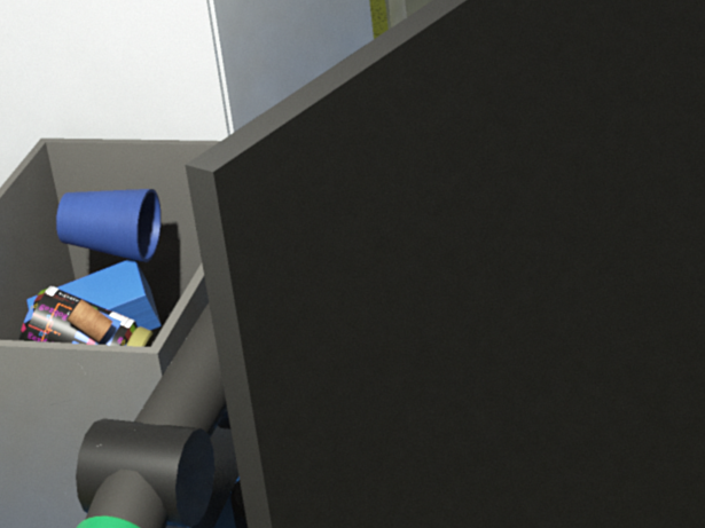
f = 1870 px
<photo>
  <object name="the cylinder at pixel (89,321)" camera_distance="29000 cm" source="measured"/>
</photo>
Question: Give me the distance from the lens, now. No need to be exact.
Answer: 29000 cm can't be right. It looks like about 167 cm.

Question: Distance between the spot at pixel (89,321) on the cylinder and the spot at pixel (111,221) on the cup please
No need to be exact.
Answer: 14 cm.

